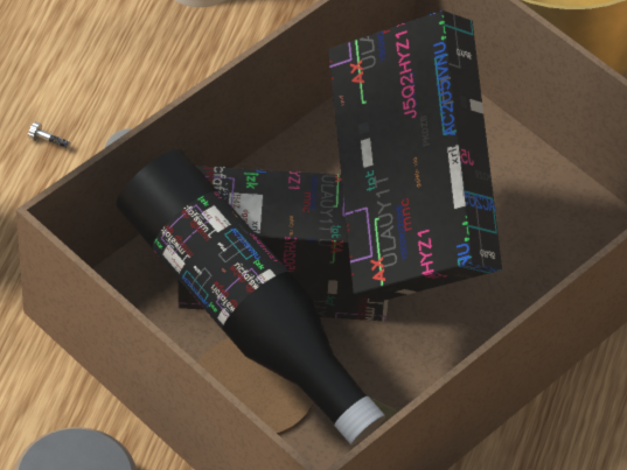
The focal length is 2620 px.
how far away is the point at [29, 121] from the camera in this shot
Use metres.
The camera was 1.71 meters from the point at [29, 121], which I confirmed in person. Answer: 1.71 meters
